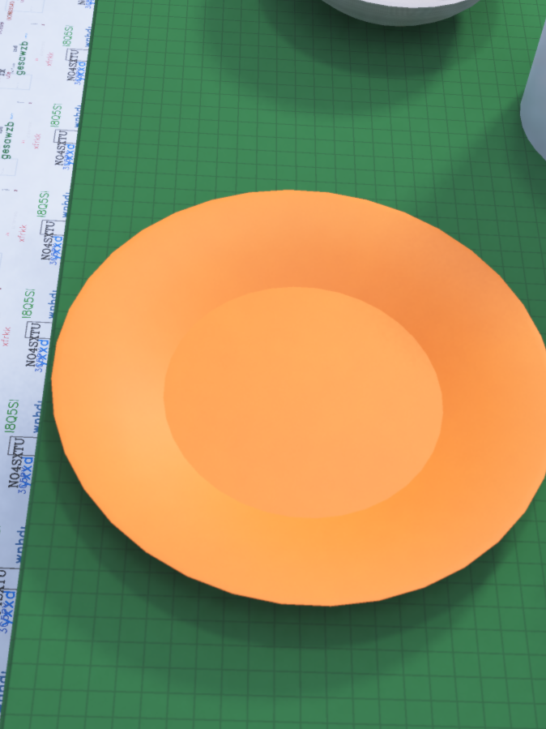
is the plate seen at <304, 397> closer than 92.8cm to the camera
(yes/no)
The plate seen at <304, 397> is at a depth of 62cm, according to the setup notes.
yes

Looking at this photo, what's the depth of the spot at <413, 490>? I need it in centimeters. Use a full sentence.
The spot at <413, 490> has a depth from the camera of 59.1cm.

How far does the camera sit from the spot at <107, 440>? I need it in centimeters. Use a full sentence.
The distance between the lens and the spot at <107, 440> is 58.4cm.

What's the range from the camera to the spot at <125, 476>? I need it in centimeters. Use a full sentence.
The range from the camera to the spot at <125, 476> is 57.3cm.

